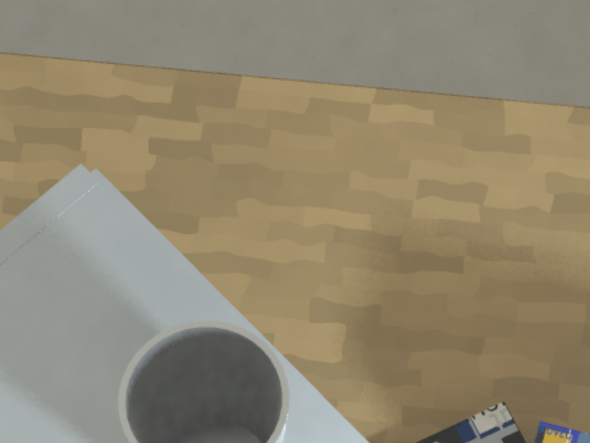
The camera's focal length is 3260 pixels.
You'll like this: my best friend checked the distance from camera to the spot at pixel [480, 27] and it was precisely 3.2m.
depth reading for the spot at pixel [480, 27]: 3.2m
